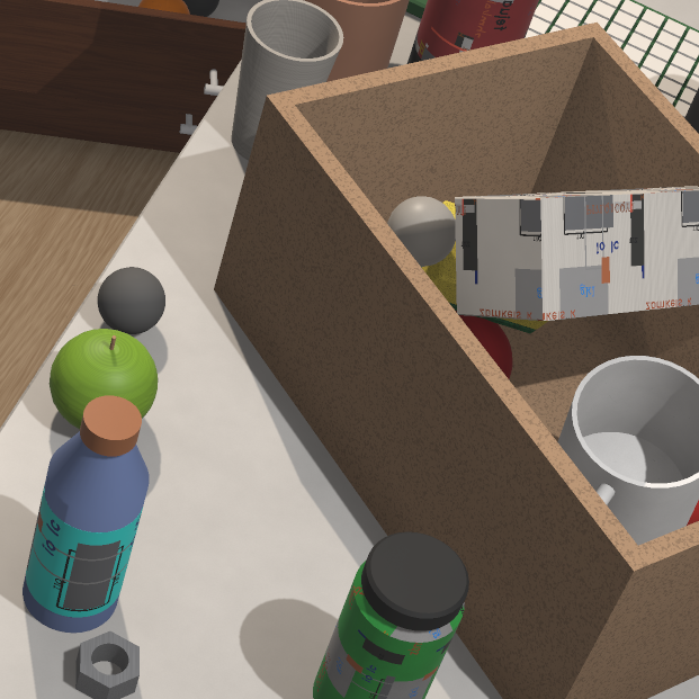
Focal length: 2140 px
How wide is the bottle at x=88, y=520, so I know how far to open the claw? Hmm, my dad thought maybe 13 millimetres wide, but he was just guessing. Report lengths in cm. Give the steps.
Distance: about 112.7 cm
Edges: (40, 502), (138, 526)
Apparent span = sqrt((138 - 40)^2 + (526 - 502)^2) = 101 px
Physical span = distance * apparent span / focal length = 112.7 * 101 / 2140 = 5.3 cm
